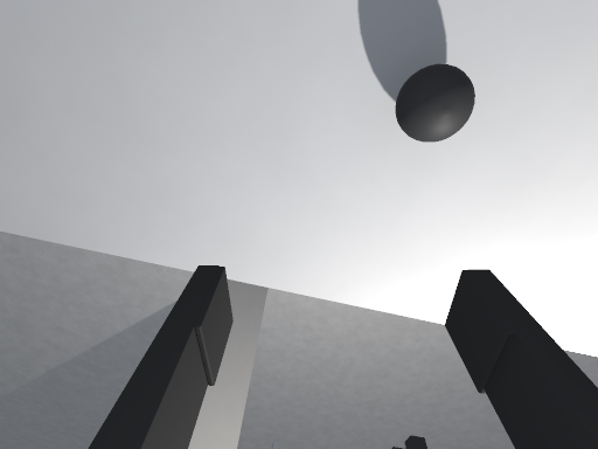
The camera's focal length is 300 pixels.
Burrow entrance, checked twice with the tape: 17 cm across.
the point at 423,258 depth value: 24.4 cm.
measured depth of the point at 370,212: 22.4 cm.
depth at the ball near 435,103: 14.8 cm.
